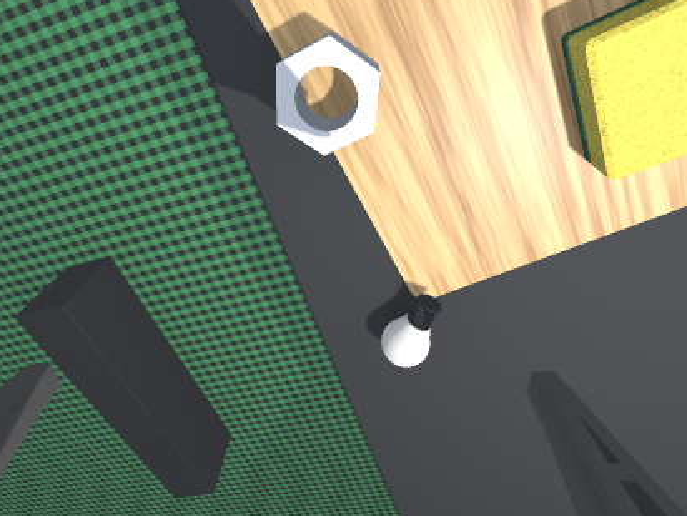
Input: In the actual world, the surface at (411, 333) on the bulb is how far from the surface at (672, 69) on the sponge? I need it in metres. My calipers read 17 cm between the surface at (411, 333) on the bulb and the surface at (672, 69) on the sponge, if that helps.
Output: 0.17
